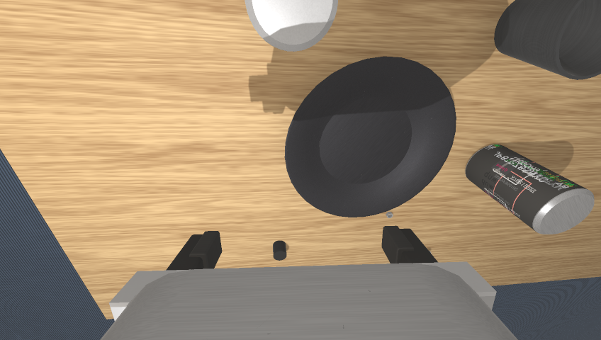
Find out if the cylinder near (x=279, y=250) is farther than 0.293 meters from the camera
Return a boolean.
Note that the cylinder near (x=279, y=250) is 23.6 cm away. false
